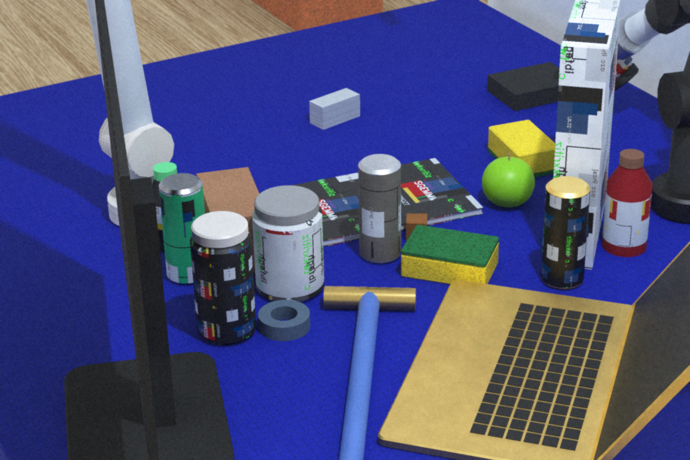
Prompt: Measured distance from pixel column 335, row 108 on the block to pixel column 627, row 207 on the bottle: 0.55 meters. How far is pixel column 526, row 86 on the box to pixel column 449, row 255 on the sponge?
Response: 0.55 meters

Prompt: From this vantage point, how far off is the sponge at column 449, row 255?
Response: The depth is 1.8 meters.

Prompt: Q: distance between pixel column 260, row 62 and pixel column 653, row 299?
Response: I get 0.98 meters.

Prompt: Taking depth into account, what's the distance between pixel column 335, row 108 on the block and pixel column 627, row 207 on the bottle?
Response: The answer is 0.55 meters.

